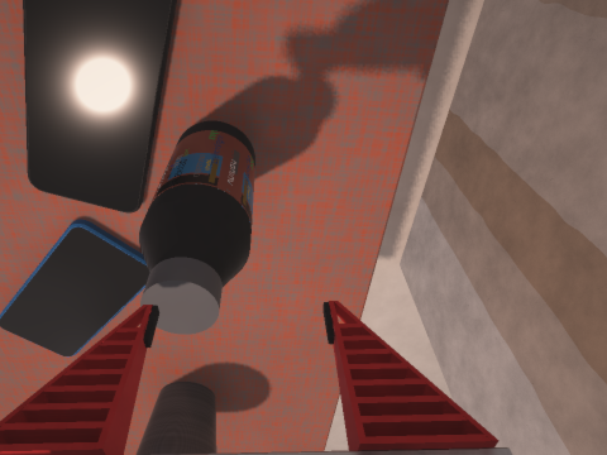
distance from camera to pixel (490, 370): 73.2 cm
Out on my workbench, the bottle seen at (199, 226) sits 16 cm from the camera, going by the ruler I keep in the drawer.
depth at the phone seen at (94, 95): 21.3 cm
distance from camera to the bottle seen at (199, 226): 16 cm
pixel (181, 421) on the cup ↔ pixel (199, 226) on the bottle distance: 26.3 cm
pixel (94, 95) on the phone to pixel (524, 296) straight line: 64.3 cm
